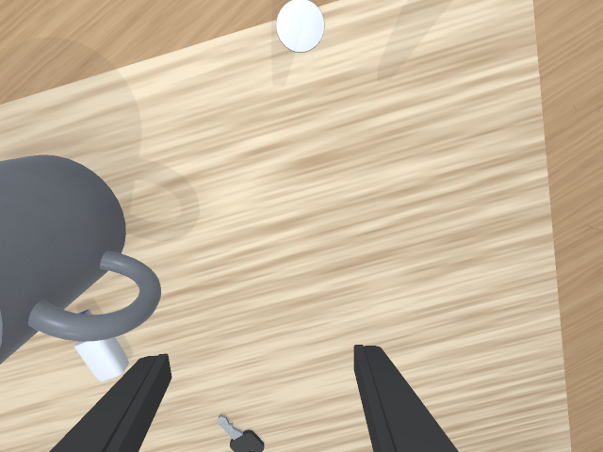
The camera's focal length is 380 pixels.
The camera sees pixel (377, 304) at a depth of 9 inches.
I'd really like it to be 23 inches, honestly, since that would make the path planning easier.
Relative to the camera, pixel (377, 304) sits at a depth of 9 inches.
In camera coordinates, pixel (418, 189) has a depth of 8 inches.
